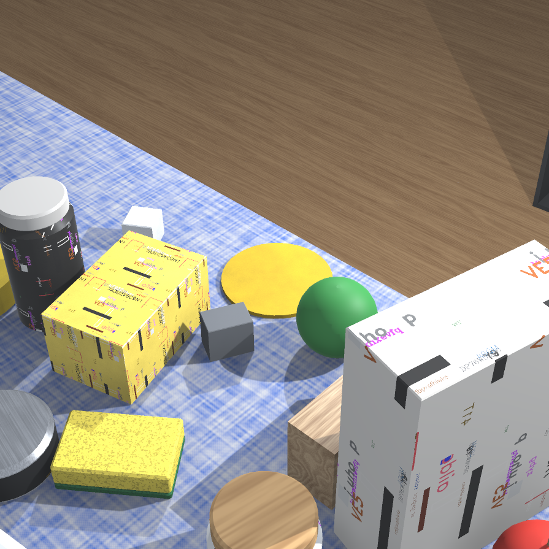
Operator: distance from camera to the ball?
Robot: 719mm
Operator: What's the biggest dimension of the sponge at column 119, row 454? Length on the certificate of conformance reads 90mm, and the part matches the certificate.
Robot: 90mm
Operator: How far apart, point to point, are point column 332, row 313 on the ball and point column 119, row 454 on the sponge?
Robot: 196mm
